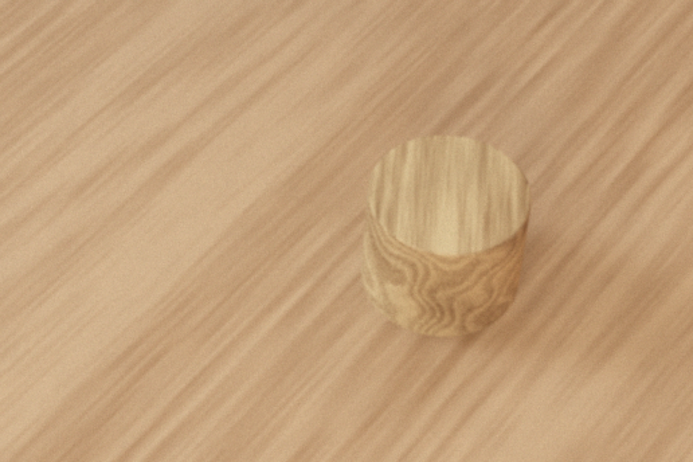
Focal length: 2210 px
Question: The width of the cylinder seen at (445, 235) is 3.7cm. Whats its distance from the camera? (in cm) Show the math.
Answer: True span = 3.7 cm (from the question)
Endpoints: (365, 224), (525, 247)
Span in pixels = sqrt((525 - 365)^2 + (247 - 224)^2) = 162 px
Distance = focal length * true span / span in pixels = 2210 * 3.7 / 162 = 50.5 cm
